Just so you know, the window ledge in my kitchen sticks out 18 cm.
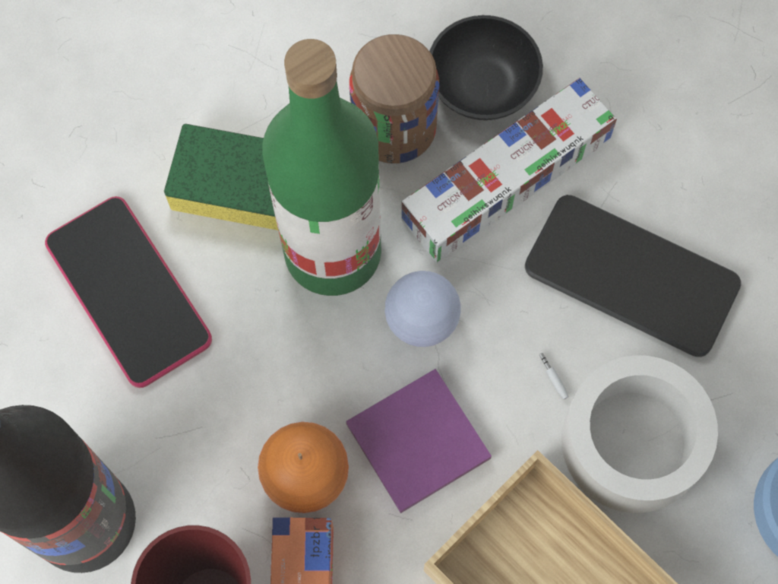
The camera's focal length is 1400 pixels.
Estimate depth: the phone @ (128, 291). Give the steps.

Physical size ~ 7.1 cm
Opposite edges: (88, 315), (167, 266)
Apparent size = sqrt((167 - 88)**2 + (315 - 266)**2) = 93 px
Depth = focal length * physical size / apparent size = 1400 * 7.1 / 93 = 106.9 cm
